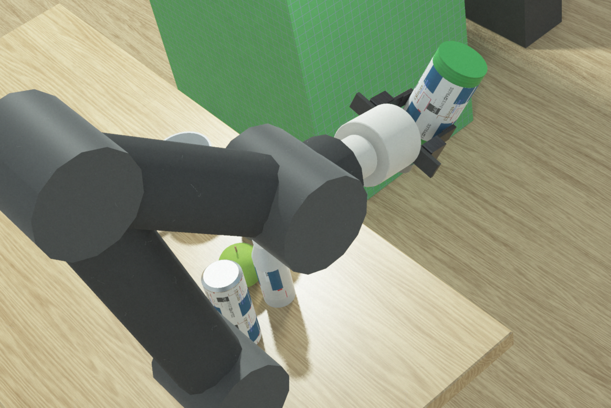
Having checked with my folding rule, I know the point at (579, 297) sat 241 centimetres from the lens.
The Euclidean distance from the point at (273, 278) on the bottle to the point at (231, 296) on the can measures 10 centimetres.
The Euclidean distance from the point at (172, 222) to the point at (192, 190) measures 3 centimetres.
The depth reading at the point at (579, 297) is 241 centimetres.
